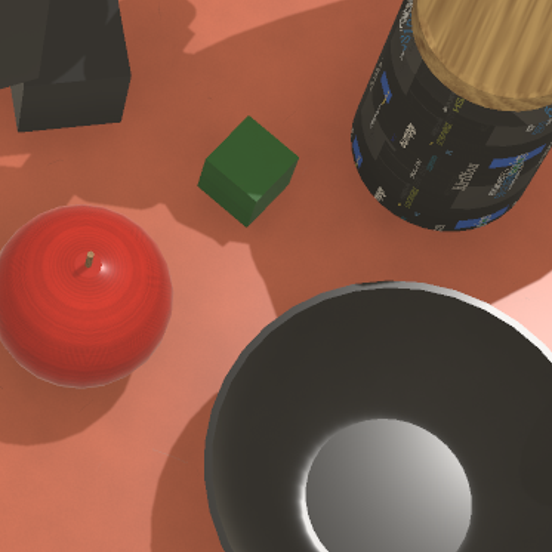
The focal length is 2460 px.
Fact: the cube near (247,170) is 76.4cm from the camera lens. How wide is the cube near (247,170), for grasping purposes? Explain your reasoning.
Depth ≈ 76.4 cm (given)
Edges: (218, 146), (277, 196)
Span in the image = √((277 - 218)² + (196 - 146)²) = 77 px
Real span = depth · span in the image / focal length = 76.4 · 77 / 2460 = 2.4 cm
